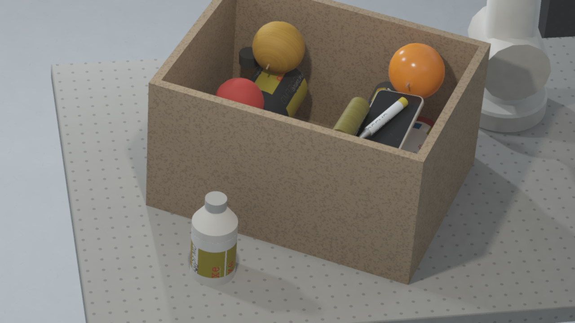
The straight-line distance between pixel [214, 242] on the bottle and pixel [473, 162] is 1.6 feet.
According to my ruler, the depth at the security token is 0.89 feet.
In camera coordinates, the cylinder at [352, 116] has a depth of 9.9 feet.
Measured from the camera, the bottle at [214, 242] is 9.6 feet away.
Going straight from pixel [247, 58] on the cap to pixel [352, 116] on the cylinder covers 0.8 feet.
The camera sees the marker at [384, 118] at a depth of 10 feet.
